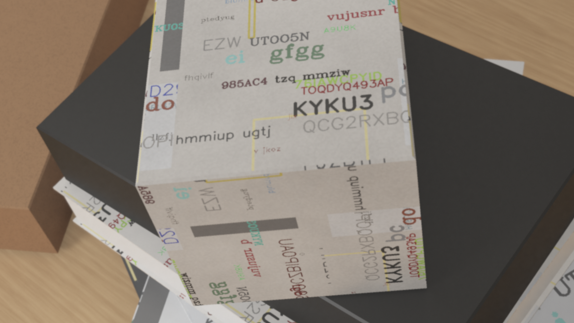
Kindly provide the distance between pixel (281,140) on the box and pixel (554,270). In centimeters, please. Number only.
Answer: 14.9
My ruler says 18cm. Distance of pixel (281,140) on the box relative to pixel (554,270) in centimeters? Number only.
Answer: 18
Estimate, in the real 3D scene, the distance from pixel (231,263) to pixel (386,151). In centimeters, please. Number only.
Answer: 7.9
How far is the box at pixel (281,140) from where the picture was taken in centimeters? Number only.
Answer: 31.3
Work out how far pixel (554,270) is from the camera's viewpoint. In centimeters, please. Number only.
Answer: 43.6
